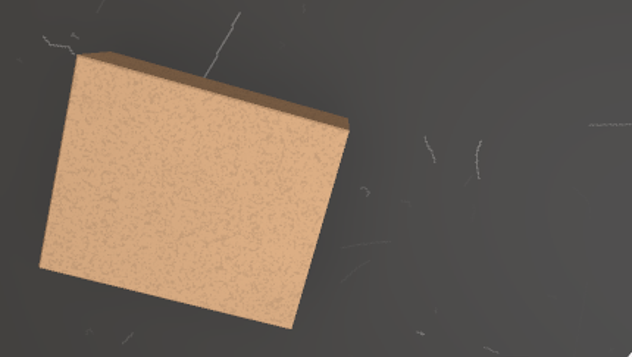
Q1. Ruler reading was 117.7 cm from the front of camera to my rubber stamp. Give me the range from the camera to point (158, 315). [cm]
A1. Approx. 27.6 cm

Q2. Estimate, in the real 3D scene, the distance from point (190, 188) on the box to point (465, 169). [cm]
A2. Approx. 12.6 cm

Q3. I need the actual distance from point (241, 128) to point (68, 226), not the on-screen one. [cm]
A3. Approx. 8.5 cm

